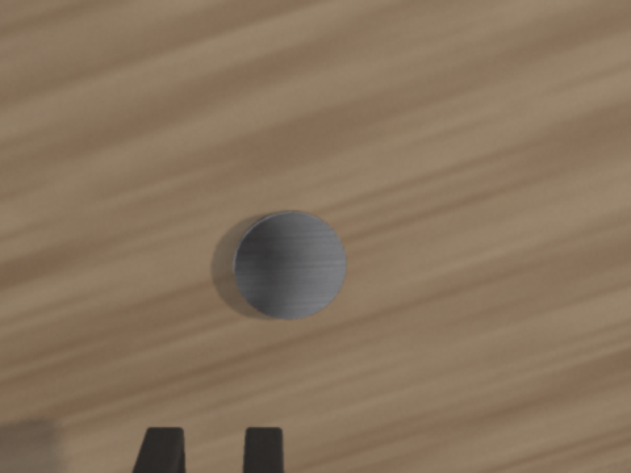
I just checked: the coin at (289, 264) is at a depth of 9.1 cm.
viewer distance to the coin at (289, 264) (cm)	9.1
